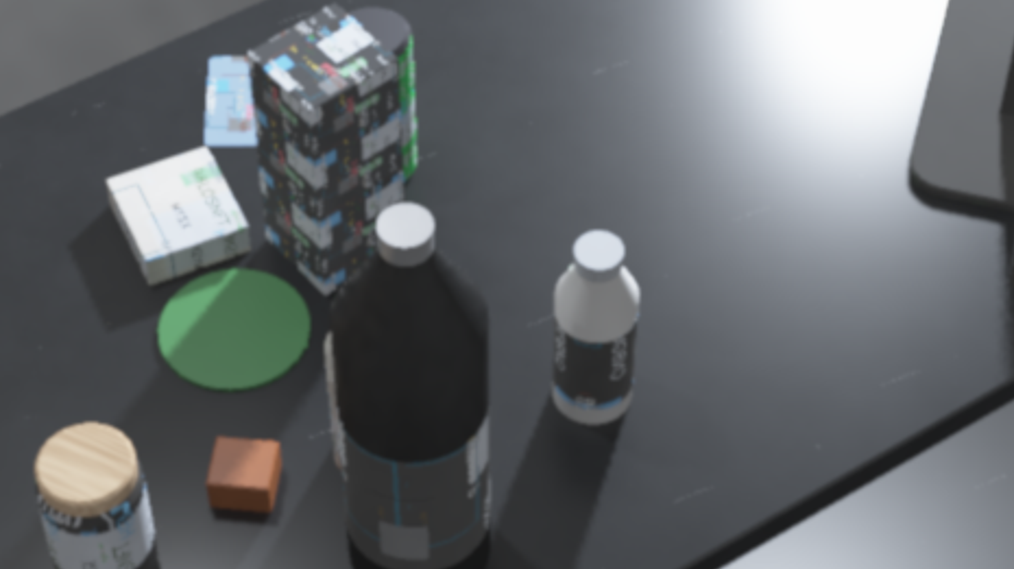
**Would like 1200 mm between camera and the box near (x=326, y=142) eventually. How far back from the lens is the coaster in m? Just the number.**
1.67

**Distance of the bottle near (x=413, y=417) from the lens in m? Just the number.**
1.39

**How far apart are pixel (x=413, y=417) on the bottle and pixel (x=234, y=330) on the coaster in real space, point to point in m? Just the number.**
0.31

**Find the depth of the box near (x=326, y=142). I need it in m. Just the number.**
1.59

